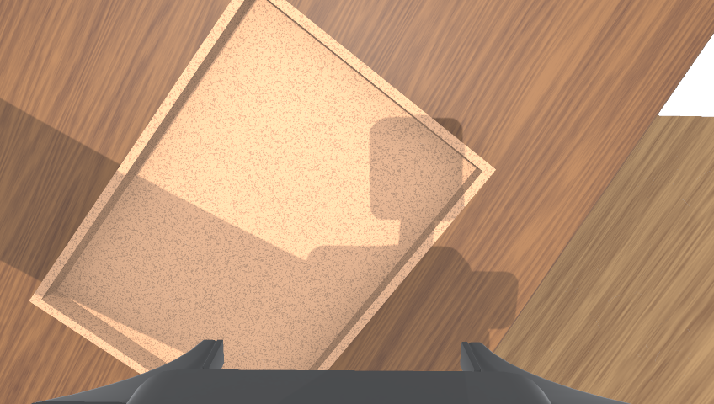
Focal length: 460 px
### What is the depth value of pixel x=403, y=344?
Approximately 27.3 cm.

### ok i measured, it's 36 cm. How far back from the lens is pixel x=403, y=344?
I'll go with the given 36 cm.

